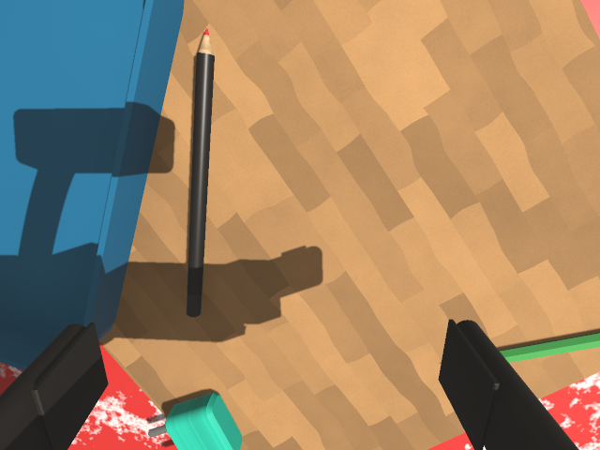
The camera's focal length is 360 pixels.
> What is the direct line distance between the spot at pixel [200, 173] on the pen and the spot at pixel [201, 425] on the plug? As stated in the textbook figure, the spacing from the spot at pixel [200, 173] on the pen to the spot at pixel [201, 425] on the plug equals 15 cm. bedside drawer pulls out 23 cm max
15 cm
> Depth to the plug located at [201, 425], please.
21.6 cm
